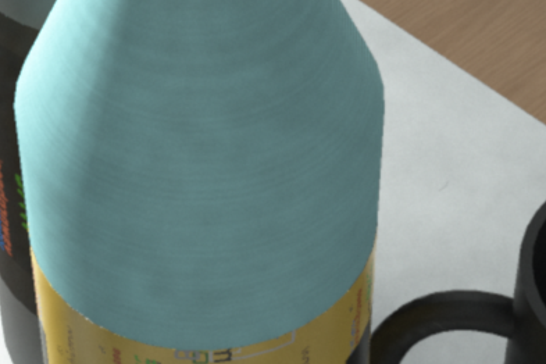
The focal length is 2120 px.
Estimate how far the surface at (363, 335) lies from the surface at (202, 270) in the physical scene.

6.7 centimeters.

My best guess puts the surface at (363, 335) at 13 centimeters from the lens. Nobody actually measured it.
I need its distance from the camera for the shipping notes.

47.3 centimeters.

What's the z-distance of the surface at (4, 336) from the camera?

62.1 centimeters.

